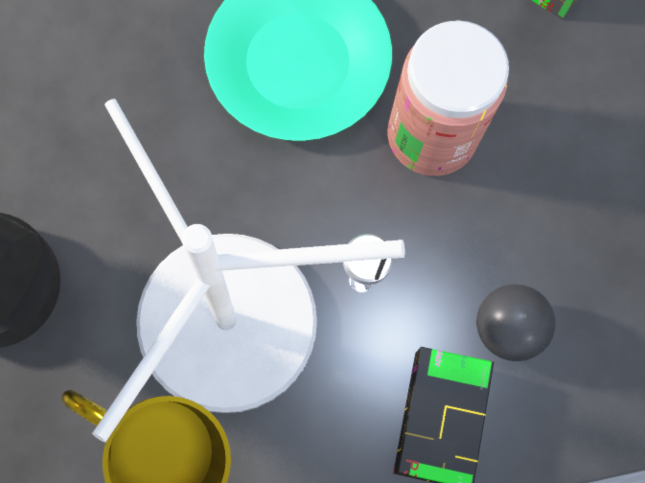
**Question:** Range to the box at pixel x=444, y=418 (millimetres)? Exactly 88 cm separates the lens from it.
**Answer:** Depth: 880 mm.

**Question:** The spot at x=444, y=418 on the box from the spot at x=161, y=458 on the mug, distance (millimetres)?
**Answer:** Straight line: 253 mm.

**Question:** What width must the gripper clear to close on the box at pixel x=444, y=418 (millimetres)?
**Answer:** 71 mm wide.

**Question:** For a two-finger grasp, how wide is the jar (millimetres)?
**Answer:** 87 mm wide.

